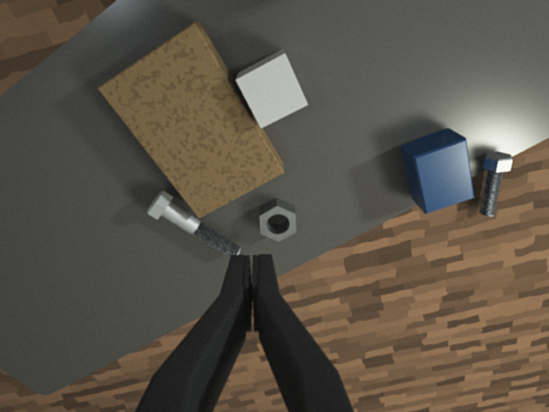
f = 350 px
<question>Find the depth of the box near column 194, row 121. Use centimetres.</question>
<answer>20.7 cm</answer>
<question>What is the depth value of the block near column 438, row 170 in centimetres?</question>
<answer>22.2 cm</answer>
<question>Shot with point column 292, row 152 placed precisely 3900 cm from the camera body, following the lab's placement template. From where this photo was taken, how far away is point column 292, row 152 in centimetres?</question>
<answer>About 23.9 cm, going by the photo. Is 3900 cm a typo?</answer>
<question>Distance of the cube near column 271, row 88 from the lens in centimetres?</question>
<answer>19.1 cm</answer>
